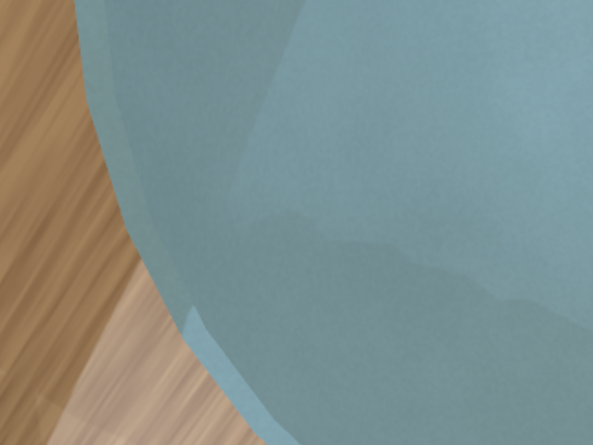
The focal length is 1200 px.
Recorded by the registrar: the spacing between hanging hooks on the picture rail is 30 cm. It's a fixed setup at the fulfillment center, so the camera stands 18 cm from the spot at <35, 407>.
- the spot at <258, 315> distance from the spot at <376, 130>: 3 cm.
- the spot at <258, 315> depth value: 13 cm.
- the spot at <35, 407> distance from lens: 18 cm.
